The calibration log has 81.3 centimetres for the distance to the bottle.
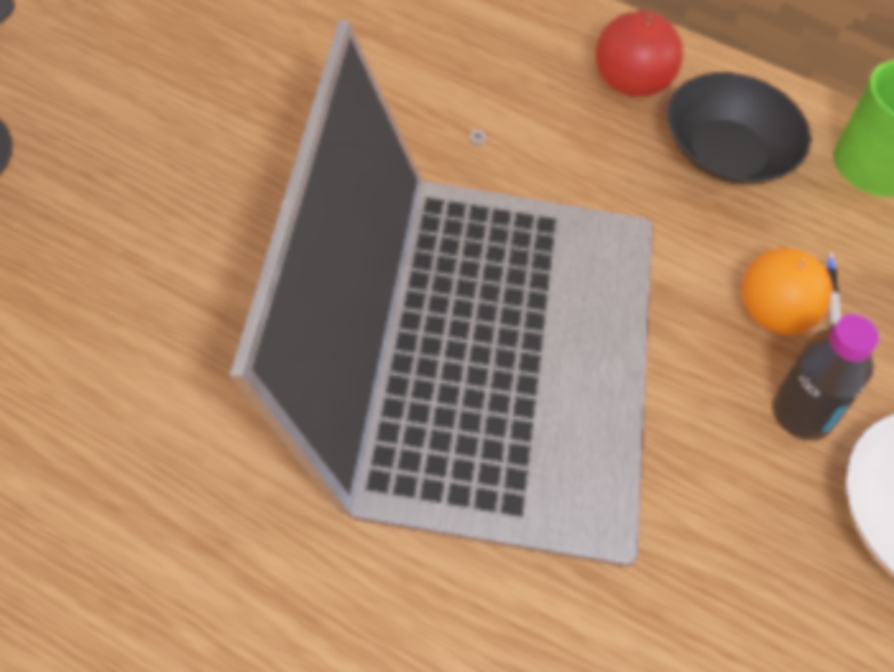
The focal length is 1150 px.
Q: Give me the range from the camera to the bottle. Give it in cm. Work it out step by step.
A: Distance from the camera ≈ 81.3 cm, as given
Answer: 81.3 cm
